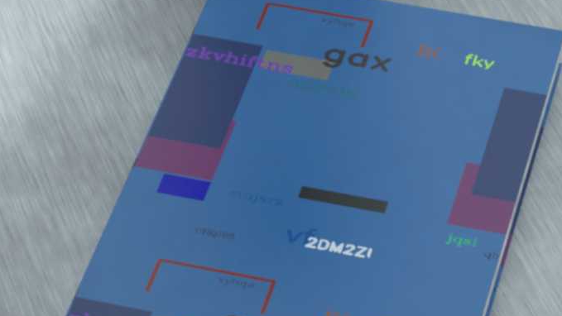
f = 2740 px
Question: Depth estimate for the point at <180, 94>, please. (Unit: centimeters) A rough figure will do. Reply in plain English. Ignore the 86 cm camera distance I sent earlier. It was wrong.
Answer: Its depth is about 110 cm.

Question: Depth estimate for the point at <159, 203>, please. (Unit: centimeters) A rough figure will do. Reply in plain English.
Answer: Approximately 106 cm.

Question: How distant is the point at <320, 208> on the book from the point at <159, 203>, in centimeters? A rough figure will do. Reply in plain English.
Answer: approx 6 cm

